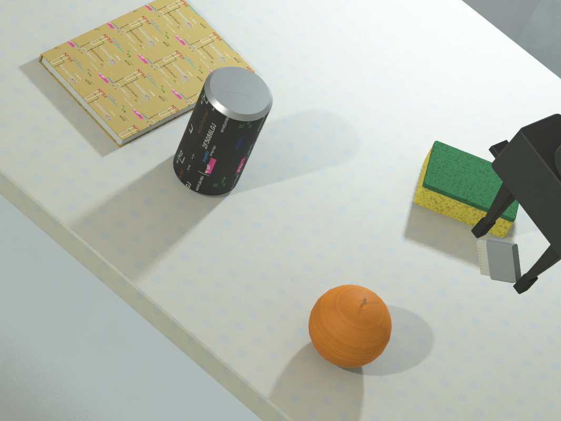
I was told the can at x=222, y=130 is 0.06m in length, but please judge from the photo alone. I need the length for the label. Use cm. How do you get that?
Distance from the camera ≈ 205.7 cm
Endpoints: (197, 193), (248, 70)
Span in the image = sqrt((248 - 197)^2 + (193 - 70)^2) = 133 px
Focal length ≈ 2180 px
Actual span = distance from the camera * span in the image / focal length = 205.7 * 133 / 2180 = 12.5 cm
